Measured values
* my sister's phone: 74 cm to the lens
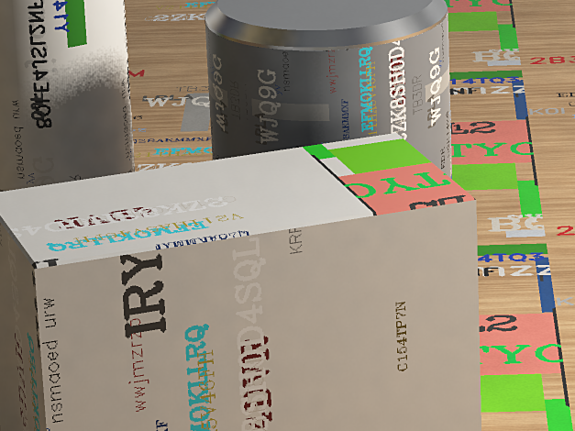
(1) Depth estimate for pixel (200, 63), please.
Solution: 124.2 cm or so.
